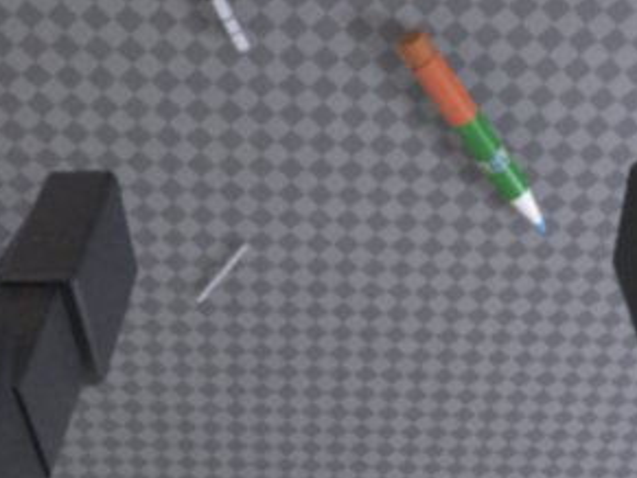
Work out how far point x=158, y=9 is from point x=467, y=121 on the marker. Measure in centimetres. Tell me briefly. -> They're about 15.9 centimetres apart.
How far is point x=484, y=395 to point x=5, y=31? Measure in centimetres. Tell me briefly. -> approx 34.4 centimetres
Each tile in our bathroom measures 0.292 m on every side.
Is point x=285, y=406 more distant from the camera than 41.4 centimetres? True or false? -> True
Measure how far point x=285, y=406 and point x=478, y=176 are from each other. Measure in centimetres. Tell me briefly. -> The distance is about 19.6 centimetres.
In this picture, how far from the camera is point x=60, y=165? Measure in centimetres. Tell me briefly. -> Around 46.1 centimetres.
